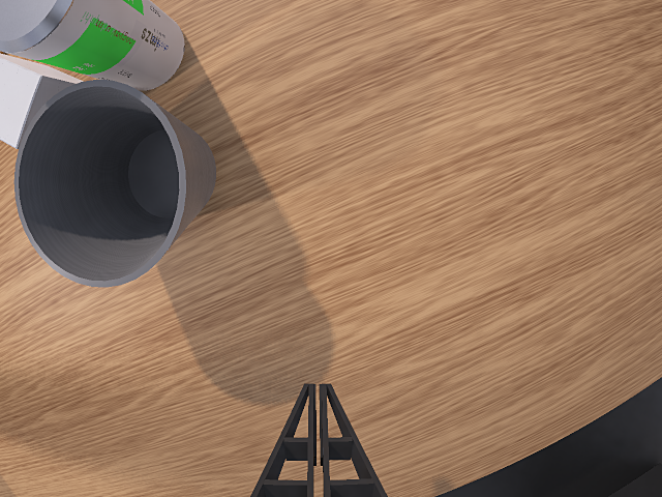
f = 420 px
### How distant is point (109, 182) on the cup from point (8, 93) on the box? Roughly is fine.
~8 centimeters.

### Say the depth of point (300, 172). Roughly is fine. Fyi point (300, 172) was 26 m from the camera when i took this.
Roughly 26 centimeters. The 26 m figure must have the wrong number or unit.

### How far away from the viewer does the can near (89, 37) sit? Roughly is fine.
~14 centimeters.

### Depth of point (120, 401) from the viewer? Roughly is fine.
~29 centimeters.

